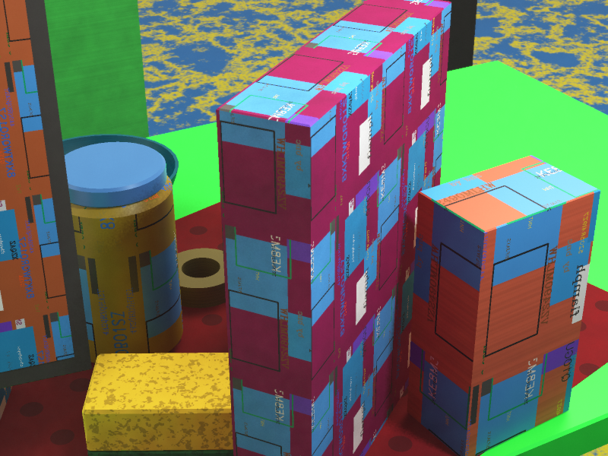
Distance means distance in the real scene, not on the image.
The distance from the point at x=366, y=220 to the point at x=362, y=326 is 72 millimetres.
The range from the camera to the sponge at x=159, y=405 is 691 millimetres.
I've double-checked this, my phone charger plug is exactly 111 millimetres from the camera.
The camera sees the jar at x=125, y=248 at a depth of 738 millimetres.
